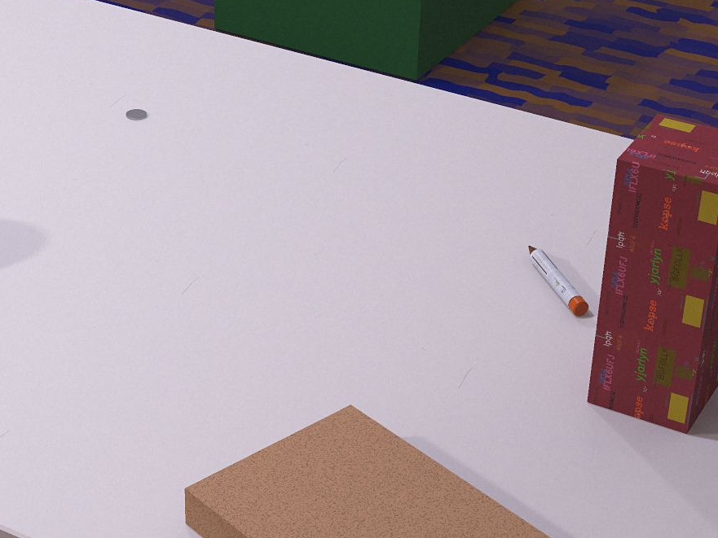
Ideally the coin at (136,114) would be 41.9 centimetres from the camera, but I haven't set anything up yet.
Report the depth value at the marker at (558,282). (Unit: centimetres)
approximately 132.4 centimetres
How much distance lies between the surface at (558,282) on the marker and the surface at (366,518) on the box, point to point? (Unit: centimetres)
approximately 33.5 centimetres
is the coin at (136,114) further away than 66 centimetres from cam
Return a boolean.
true
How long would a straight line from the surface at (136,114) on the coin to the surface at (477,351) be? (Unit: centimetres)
approximately 45 centimetres
